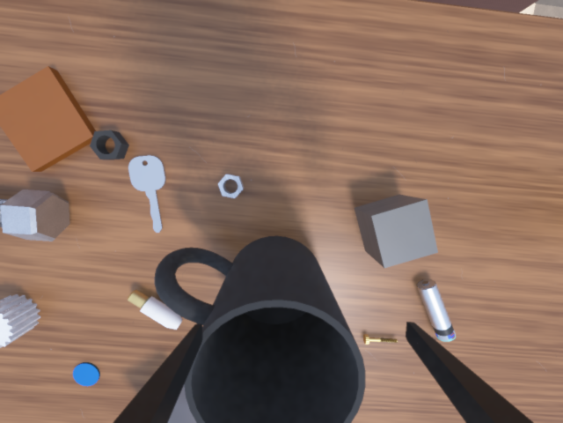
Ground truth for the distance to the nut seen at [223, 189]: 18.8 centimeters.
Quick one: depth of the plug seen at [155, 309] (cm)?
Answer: 19.7 centimeters.
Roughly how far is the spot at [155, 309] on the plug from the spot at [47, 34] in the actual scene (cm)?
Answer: 20.9 centimeters.
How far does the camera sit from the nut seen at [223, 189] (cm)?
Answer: 18.8 centimeters.
